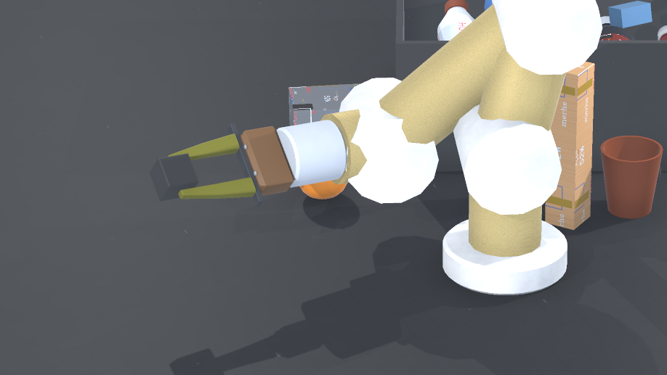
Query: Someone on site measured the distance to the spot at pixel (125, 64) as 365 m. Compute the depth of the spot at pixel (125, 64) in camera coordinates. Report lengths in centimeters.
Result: 365 m can't be right. It looks like about 365 cm.
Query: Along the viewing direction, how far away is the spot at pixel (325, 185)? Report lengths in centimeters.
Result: Roughly 324 cm.
